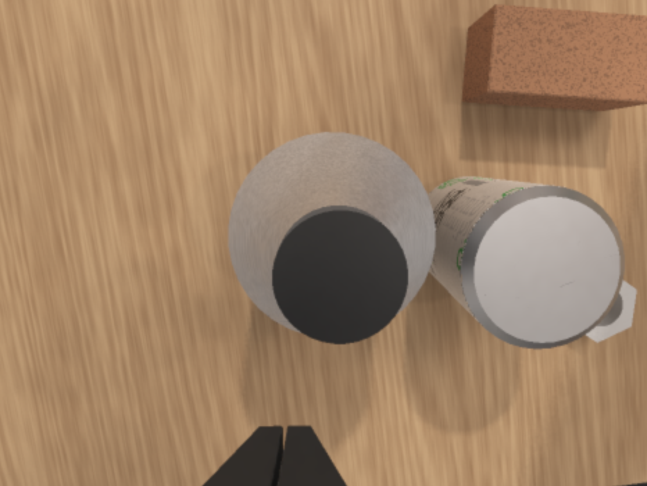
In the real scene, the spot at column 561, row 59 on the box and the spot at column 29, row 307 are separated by 326 mm, point to point.
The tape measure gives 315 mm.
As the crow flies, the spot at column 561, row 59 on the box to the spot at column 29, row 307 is 315 mm.
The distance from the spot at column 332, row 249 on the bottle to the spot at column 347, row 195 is 30 mm.
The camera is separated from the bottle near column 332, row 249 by 118 mm.
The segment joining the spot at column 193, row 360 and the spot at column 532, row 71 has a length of 242 mm.
